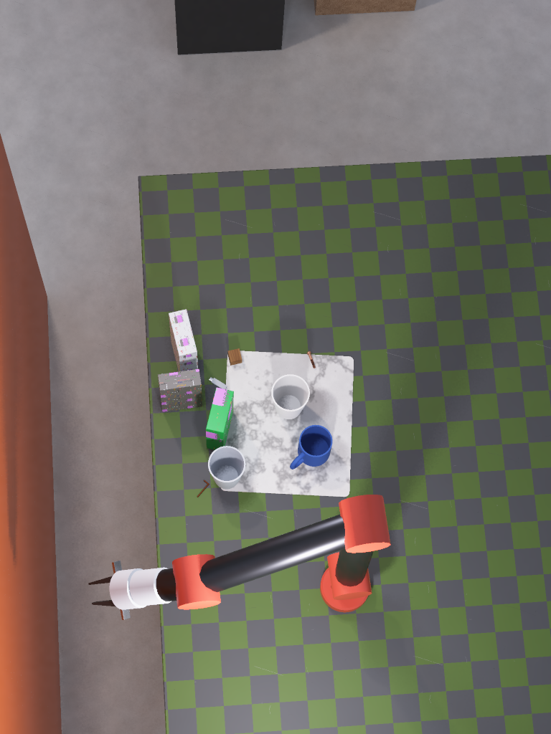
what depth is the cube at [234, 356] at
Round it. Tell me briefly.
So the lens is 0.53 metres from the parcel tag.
3.8 metres from the camera.
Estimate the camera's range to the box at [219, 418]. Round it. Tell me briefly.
3.6 metres.
